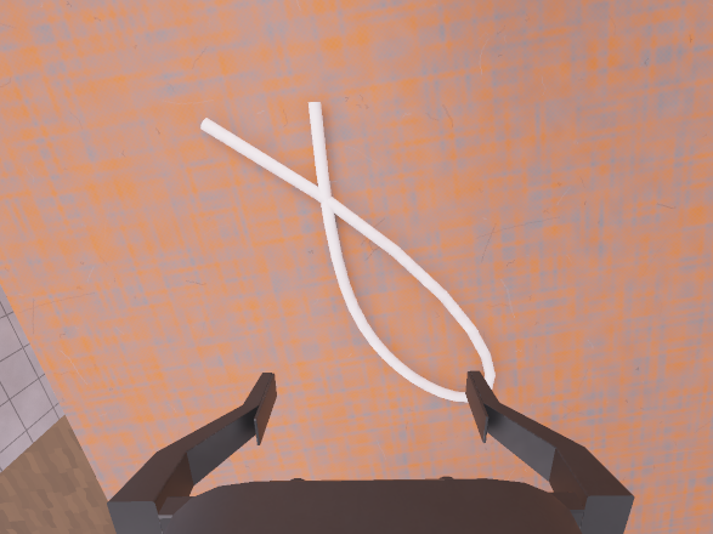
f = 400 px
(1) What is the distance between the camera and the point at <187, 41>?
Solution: Approximately 7.1in
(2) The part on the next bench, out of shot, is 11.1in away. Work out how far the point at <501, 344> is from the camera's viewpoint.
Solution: Approximately 8.7in
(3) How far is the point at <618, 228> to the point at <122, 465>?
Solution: Approximately 12.4in
